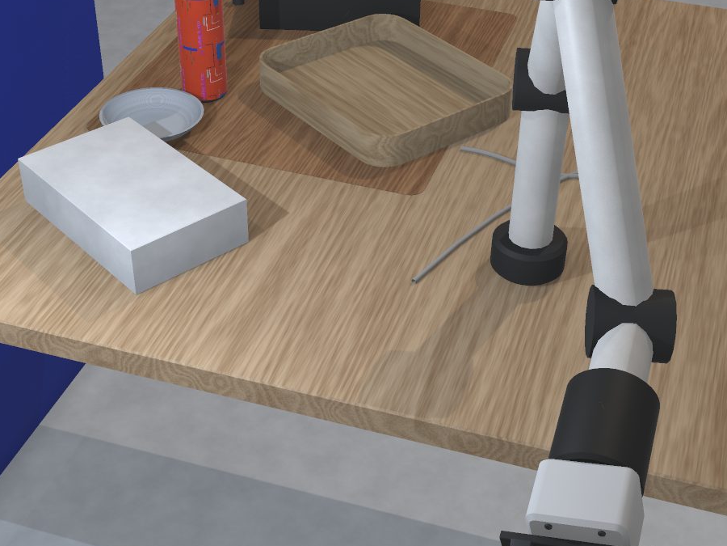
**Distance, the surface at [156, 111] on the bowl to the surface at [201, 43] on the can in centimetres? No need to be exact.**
About 9 cm

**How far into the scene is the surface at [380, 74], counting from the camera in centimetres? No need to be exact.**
About 149 cm

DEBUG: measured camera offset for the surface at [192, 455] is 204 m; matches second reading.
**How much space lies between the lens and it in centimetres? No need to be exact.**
I think there's been a mix-up: it looks like 204 cm, not 204 m.

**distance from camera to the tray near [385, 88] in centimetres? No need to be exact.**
About 146 cm

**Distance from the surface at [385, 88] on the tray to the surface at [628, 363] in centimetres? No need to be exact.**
About 68 cm

